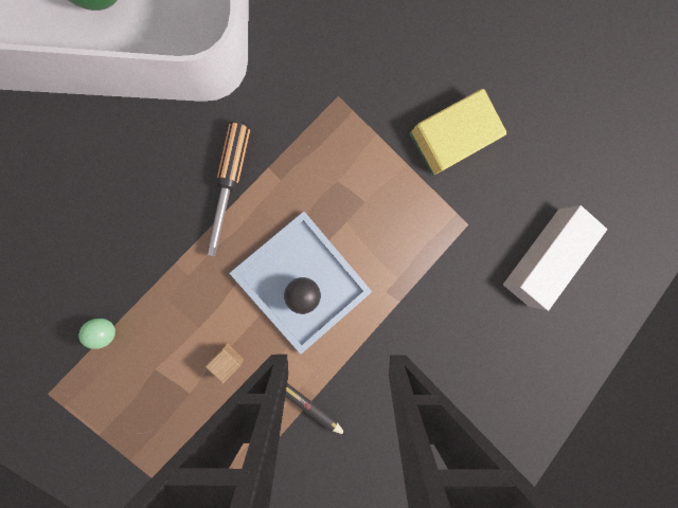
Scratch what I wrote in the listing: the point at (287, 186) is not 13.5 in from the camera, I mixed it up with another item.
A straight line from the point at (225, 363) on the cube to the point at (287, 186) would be 8 in long.
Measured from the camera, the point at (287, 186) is 15.9 in away.
